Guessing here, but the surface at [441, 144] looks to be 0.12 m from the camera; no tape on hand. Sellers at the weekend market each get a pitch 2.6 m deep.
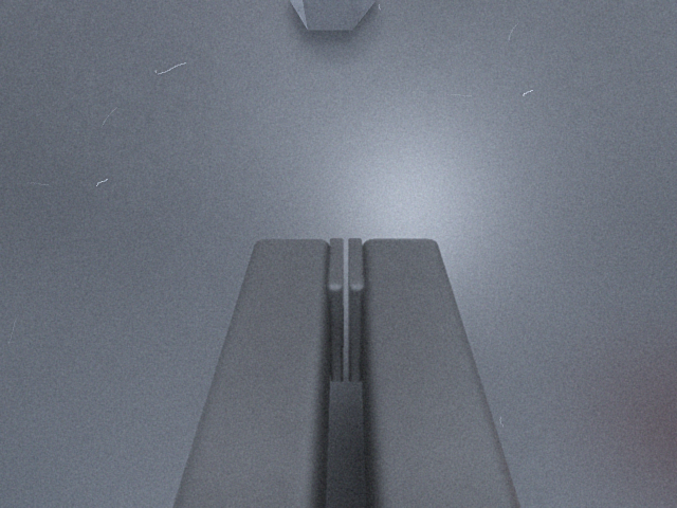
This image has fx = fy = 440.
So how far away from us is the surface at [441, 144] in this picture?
0.16 m
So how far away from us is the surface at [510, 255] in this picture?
0.145 m
